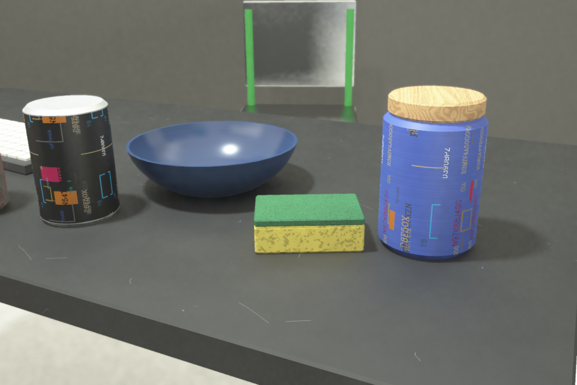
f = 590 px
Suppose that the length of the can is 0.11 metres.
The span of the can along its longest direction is 0.11 metres.
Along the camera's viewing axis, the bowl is 0.638 metres out.
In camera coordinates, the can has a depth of 0.471 metres.
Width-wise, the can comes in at 0.064 metres.
